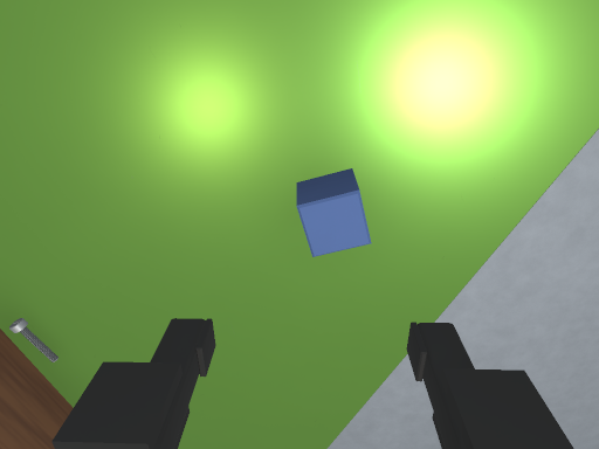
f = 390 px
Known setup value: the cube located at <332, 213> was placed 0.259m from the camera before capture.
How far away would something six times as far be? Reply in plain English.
That would be 1.554m.
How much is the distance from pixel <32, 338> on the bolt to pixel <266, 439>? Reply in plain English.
It comes to 0.272m.
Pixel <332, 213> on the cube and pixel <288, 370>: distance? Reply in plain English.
I get 0.21m.
